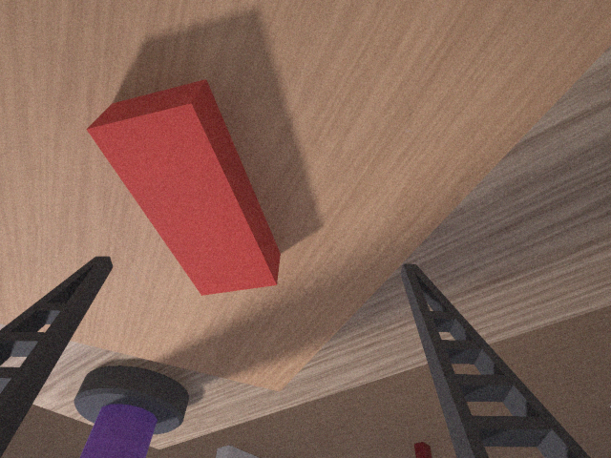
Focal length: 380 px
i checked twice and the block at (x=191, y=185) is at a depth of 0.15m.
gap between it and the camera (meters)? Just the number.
0.15

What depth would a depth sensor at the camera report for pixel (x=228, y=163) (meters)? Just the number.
0.15

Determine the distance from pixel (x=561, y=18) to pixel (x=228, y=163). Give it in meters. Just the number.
0.13

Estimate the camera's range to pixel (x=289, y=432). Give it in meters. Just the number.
2.37

